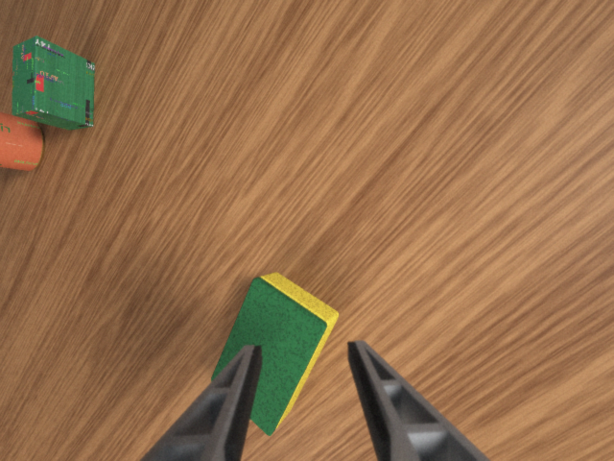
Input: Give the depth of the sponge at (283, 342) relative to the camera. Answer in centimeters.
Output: Roughly 17.9cm
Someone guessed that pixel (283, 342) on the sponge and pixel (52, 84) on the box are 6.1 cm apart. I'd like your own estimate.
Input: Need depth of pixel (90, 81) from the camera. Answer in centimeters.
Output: Roughly 30.9cm
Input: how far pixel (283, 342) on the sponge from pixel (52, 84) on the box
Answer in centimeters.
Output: Roughly 34cm
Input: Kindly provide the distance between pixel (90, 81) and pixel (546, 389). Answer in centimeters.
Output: Roughly 47.3cm
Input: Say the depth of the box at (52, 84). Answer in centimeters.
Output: Roughly 27.9cm
